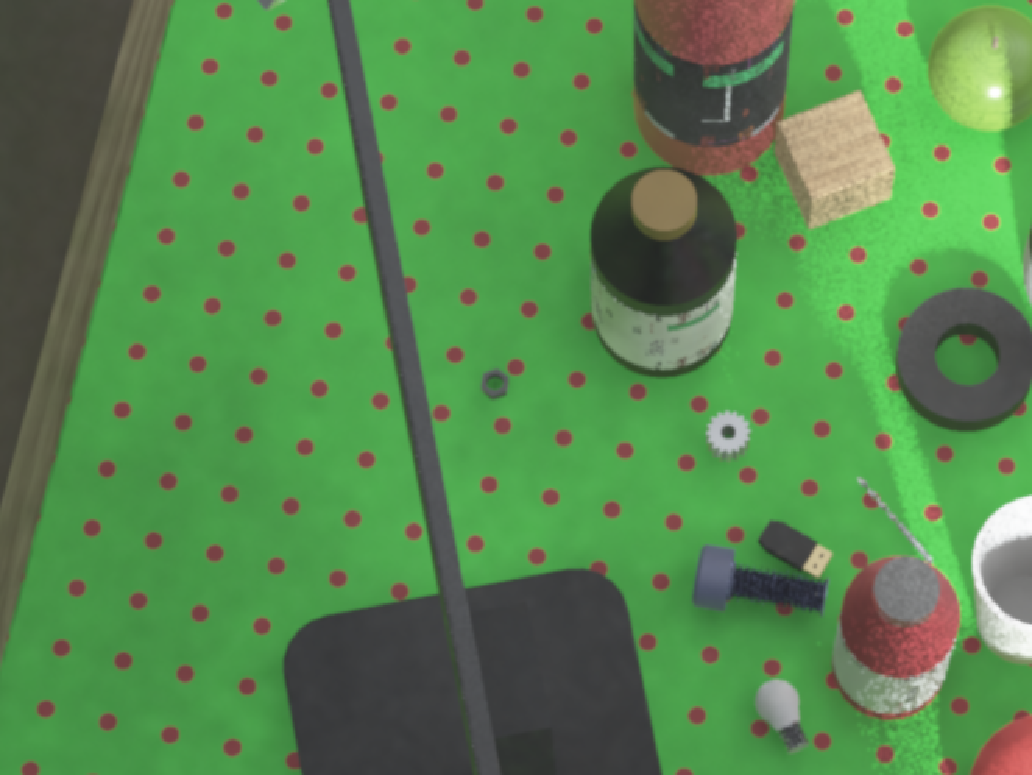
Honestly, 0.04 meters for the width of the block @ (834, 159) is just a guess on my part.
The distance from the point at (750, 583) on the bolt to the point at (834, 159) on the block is 0.21 meters.
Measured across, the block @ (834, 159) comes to 0.05 meters.
